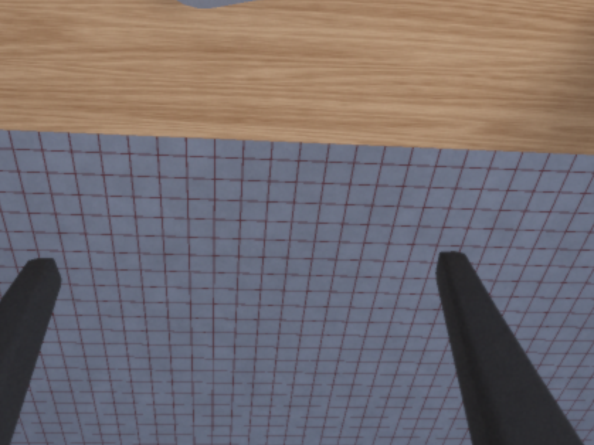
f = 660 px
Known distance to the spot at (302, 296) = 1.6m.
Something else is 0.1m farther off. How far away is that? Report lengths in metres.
1.7m

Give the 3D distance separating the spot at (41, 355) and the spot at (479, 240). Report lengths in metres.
1.14m

